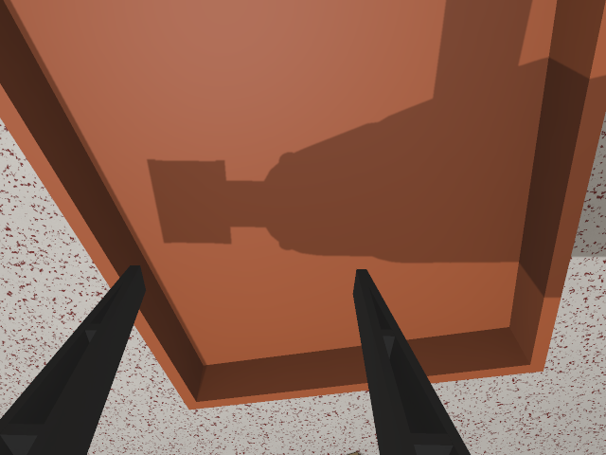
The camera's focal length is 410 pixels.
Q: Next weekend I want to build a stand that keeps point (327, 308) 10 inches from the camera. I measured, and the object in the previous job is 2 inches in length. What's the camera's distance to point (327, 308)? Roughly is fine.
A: 7 inches
